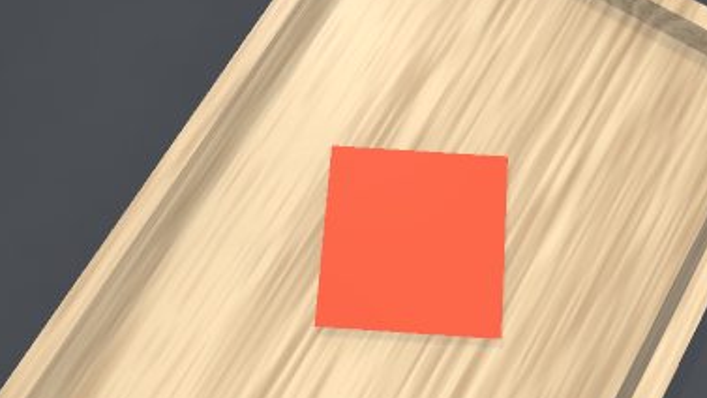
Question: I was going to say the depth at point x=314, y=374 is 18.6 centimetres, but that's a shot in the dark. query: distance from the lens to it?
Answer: The distance between the lens and point x=314, y=374 is 20 centimetres.

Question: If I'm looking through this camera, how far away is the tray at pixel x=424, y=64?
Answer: The tray at pixel x=424, y=64 sits 21.3 centimetres from the camera.

